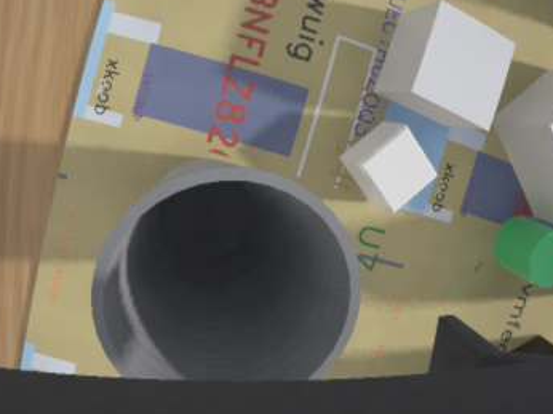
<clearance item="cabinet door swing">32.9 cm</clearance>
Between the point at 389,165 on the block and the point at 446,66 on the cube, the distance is 4.9 cm.
